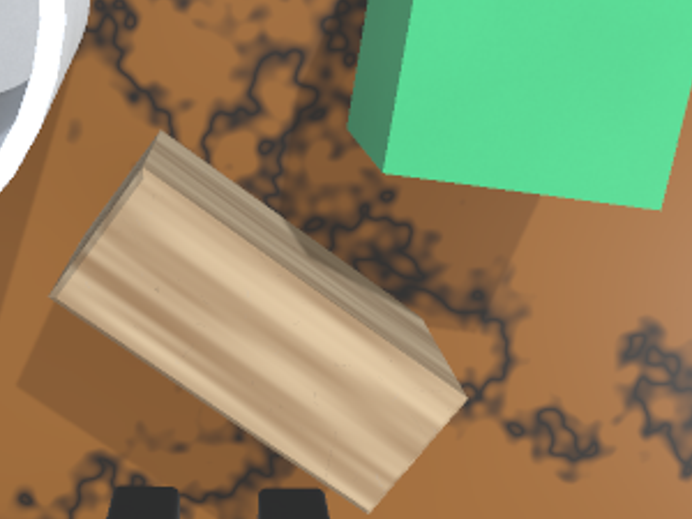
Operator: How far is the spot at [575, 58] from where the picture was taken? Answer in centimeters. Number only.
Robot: 15
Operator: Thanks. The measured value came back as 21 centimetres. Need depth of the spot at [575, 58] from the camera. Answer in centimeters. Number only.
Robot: 21
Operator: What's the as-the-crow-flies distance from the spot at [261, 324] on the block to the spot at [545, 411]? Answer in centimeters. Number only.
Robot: 13
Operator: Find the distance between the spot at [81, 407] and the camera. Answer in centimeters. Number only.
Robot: 29
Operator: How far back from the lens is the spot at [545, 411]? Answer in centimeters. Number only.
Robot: 31
